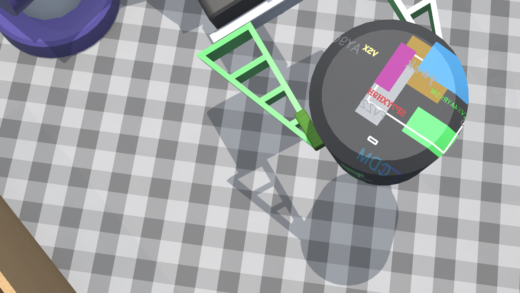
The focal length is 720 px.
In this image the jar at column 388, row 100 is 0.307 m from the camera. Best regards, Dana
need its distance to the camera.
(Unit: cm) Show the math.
Distance from the camera = 30.7 cm (from the question)
So the depth is 30.7 cm.
